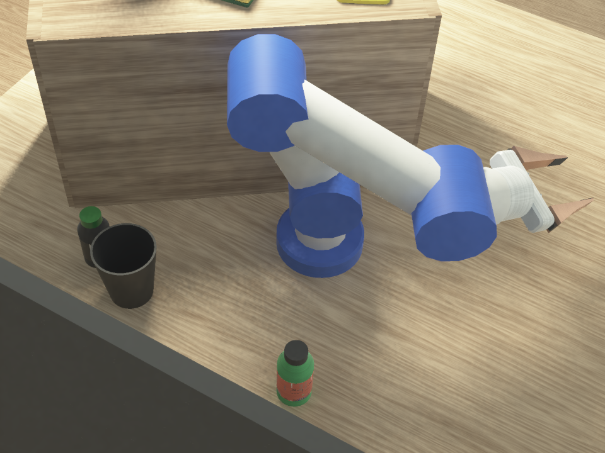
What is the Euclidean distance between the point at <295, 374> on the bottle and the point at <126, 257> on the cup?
12.6 in

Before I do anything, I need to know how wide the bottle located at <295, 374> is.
1.8 in

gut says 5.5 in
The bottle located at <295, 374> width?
1.8 in

